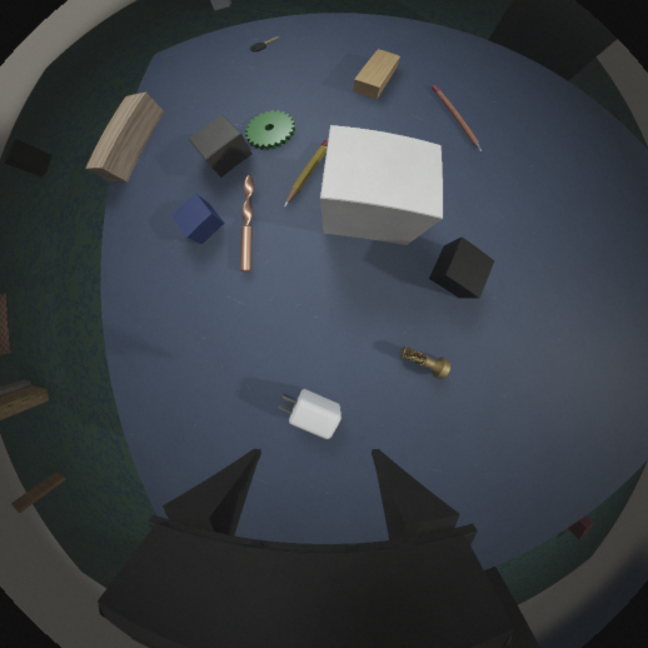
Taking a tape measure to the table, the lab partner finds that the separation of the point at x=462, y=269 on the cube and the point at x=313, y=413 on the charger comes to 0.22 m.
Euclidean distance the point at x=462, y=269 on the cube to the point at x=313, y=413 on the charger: 0.22 m
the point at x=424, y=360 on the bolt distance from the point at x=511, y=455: 0.266 m
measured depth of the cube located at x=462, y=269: 0.241 m
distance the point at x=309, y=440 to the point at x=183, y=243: 0.308 m
